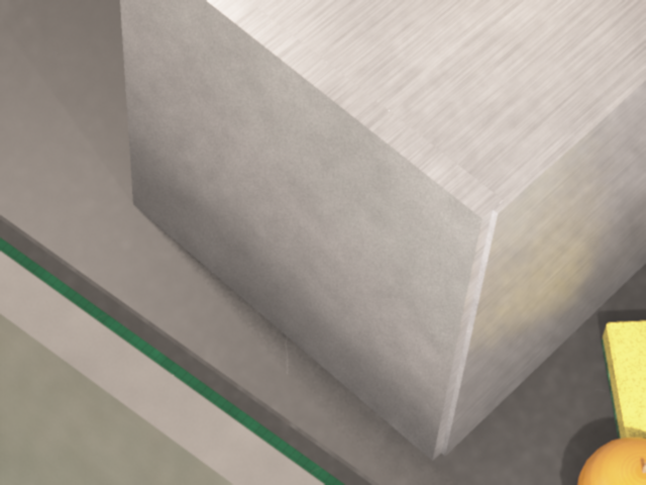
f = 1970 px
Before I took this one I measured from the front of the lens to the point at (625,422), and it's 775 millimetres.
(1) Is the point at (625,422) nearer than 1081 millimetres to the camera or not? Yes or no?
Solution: Yes.
